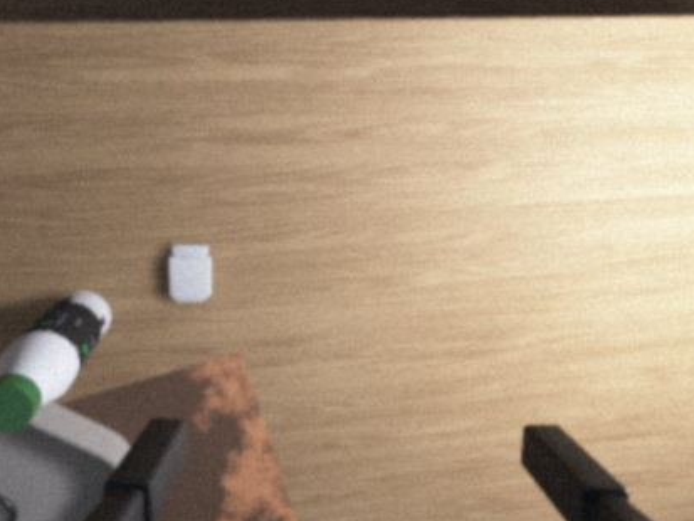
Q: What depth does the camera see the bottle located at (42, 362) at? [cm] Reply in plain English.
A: Seen from the camera, the bottle located at (42, 362) lies at a depth of 28.9 cm.
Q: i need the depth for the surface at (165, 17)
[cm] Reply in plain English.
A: The depth of the surface at (165, 17) is 114.6 cm.
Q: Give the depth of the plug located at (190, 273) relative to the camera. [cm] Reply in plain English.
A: The plug located at (190, 273) sits 39.3 cm from the camera.
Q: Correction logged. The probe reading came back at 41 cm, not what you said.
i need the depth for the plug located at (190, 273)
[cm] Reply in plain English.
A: The camera is separated from the plug located at (190, 273) by 41 cm.
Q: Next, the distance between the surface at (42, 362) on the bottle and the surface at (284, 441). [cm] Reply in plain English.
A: The 3D distance between the surface at (42, 362) on the bottle and the surface at (284, 441) comes to 25 cm.
